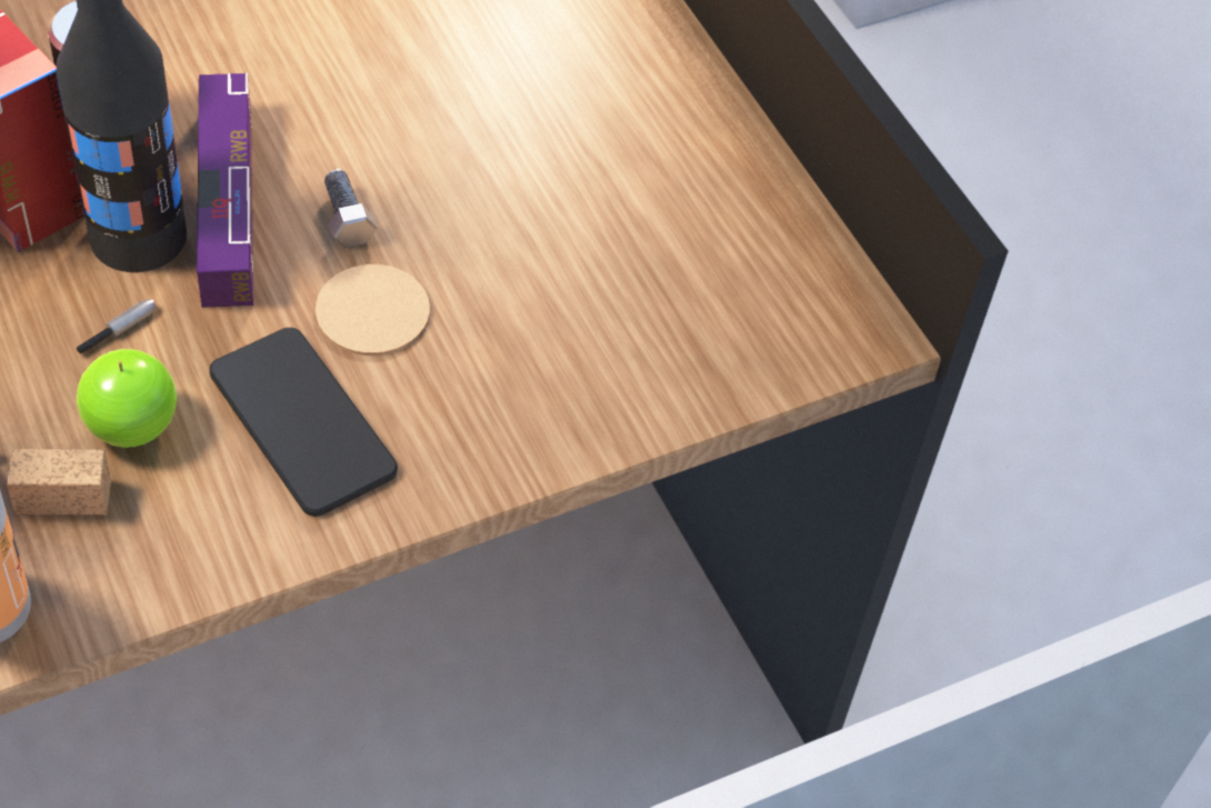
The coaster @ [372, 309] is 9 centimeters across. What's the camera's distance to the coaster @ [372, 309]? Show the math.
True size = 9.0 cm (as stated)
Edge pixels: (316, 310), (429, 310)
Size in the image = 429 - 316 = 113 px
Focal length: about 2030 px
Distance from the camera = focal length * true size / size in the image = 2030 * 9.0 / 113 = 161.7 cm
